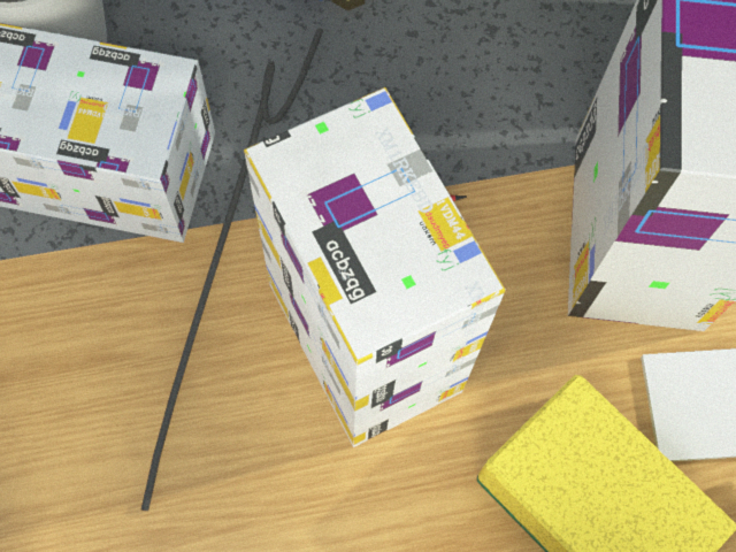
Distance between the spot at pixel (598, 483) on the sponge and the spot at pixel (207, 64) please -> 311 mm
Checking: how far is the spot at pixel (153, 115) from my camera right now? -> 497 mm
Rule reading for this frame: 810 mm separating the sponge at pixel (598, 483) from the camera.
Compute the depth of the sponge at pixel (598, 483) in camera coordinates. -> 810 mm
